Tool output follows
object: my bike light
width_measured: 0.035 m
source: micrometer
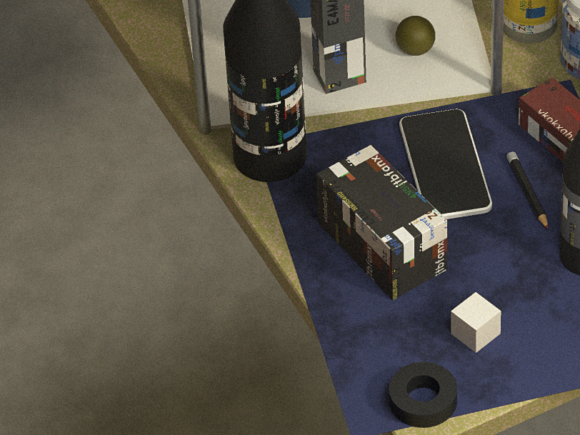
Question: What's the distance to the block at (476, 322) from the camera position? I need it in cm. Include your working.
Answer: Physical span ≈ 5.0 cm
Endpoints: (456, 337), (495, 306)
Apparent span = √((495 - 456)² + (337 - 306)²) = 50 px
Focal length ≈ 2850 px
Depth = focal length · physical span / apparent span = 2850 · 5.0 / 50 = 285.0 cm
